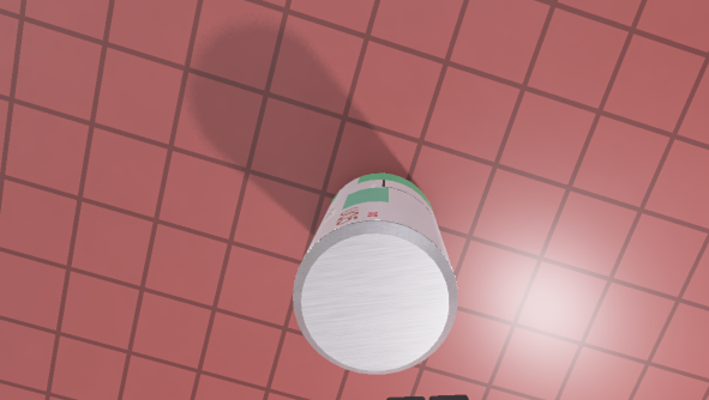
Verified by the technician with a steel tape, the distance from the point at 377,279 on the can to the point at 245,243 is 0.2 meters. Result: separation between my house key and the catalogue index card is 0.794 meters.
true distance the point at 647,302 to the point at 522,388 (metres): 0.13
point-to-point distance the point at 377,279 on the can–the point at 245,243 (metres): 0.2
